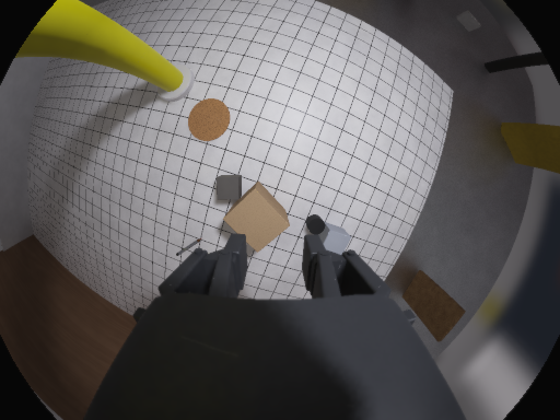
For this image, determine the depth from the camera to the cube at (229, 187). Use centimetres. 34.6 cm
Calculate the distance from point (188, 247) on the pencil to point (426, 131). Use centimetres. 67.4 cm
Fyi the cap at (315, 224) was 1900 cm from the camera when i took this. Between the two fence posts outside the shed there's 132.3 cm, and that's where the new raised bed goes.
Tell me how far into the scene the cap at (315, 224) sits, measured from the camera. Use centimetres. I think there's been a mix-up: it looks like 39.2 cm, not 1900 cm.
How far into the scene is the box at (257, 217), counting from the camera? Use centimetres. 30.7 cm
